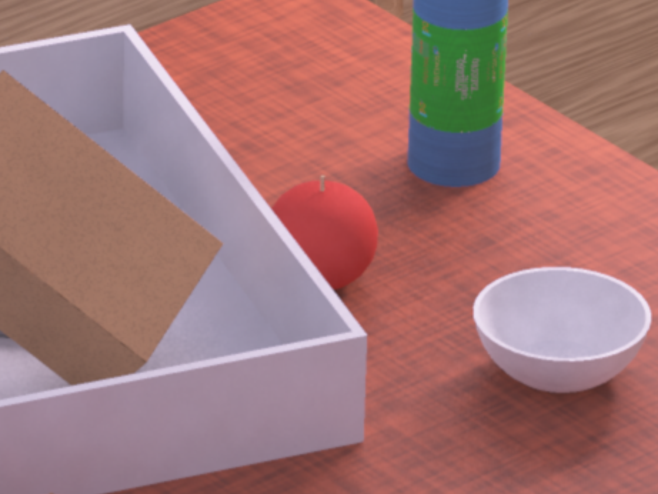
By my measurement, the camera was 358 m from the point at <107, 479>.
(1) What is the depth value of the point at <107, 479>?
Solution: About 358 centimetres, going by the photo. Is 358 m a typo?
